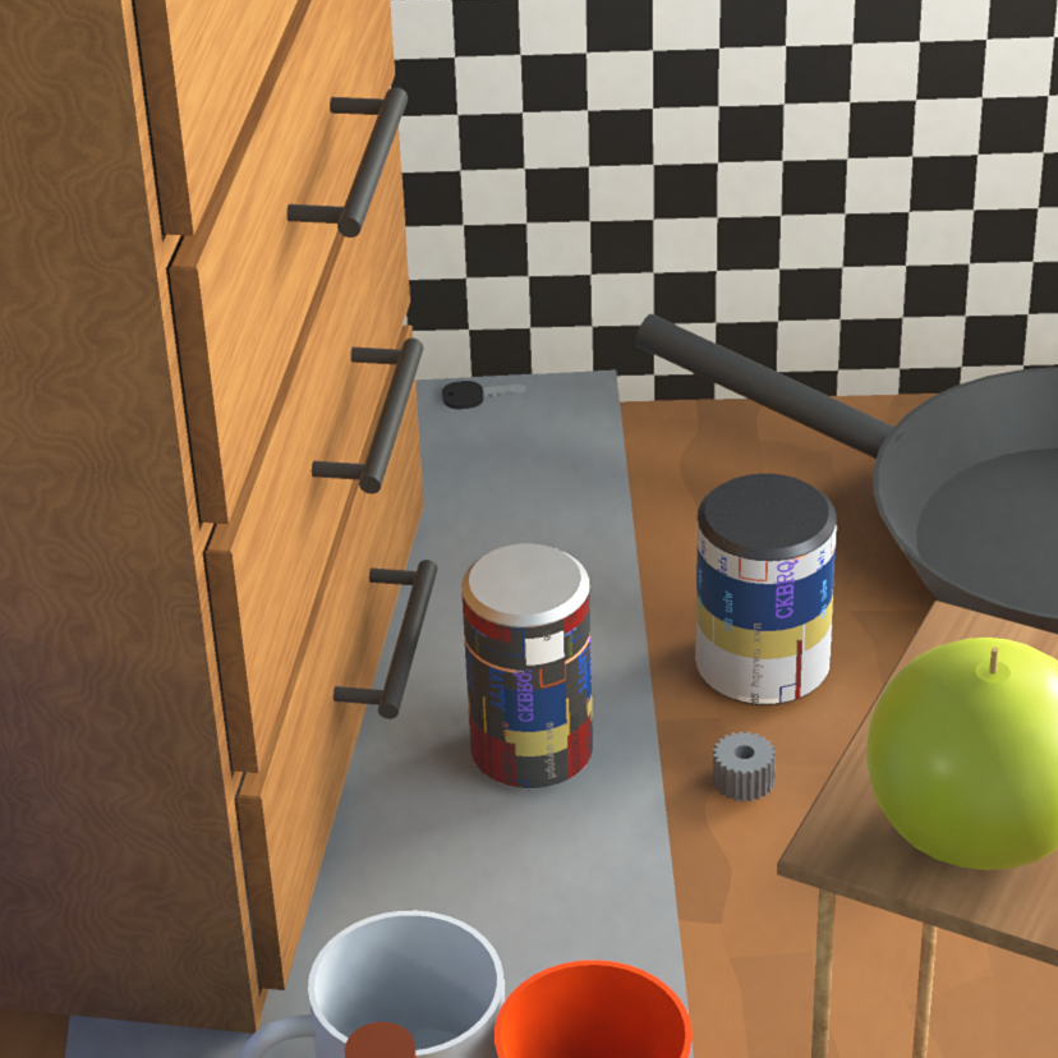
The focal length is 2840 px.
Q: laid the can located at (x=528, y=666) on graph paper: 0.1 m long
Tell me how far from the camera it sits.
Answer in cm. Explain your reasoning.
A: True size = 10.0 cm, as given
Opposite edges: (522, 545), (536, 788)
Size in pixels = √((536 − 522)² + (788 − 545)²) = 243 px
Depth = focal length × true size ÷ size in pixels = 2840 × 10.0 ÷ 243 = 116.9 cm
